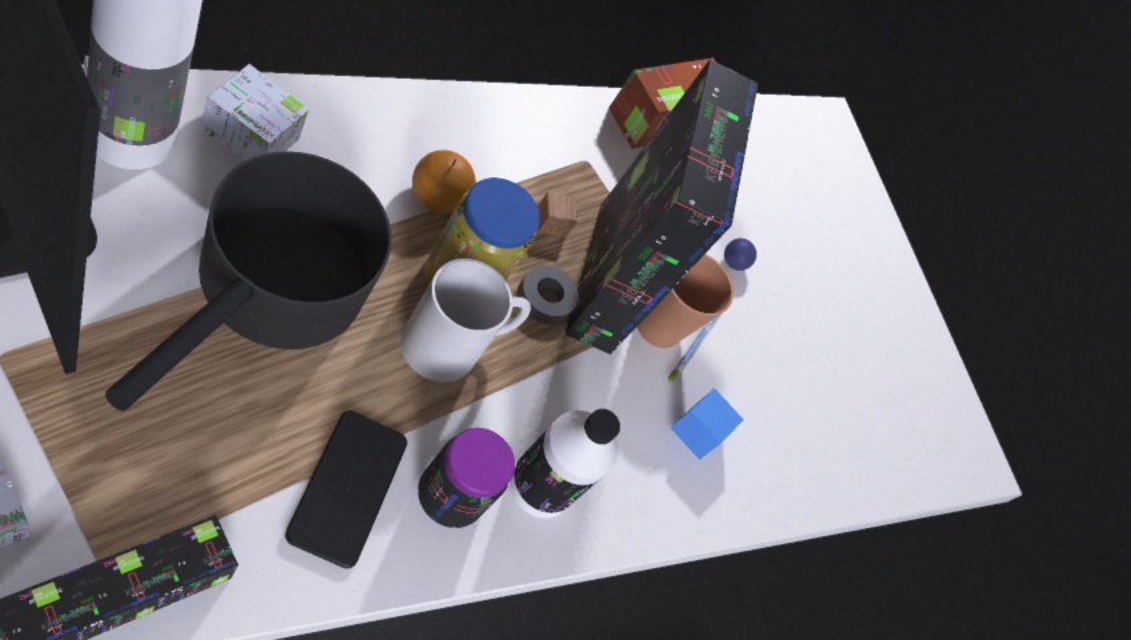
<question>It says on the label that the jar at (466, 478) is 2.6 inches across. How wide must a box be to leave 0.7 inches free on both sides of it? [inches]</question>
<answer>4</answer>
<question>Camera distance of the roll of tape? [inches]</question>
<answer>48.6</answer>
